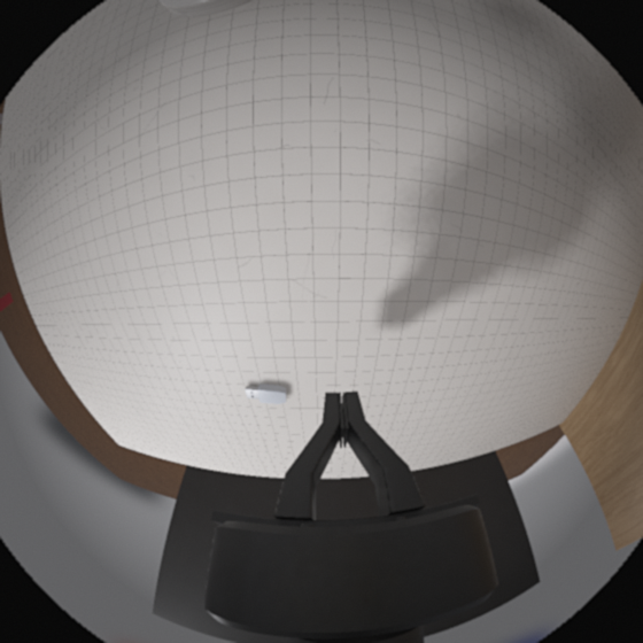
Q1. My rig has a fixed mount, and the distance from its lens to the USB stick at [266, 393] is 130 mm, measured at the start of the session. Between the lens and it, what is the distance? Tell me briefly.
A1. The distance between the lens and the USB stick at [266, 393] is 130 mm.

